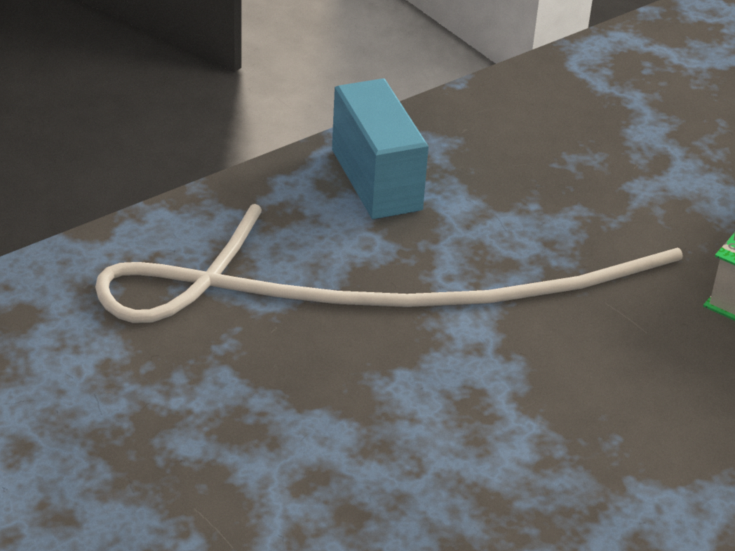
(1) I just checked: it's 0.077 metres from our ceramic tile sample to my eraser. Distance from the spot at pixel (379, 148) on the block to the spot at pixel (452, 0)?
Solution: 1.613 metres
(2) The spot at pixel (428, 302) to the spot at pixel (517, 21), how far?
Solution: 1.549 metres
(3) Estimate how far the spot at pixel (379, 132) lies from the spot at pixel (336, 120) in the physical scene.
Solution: 0.035 metres
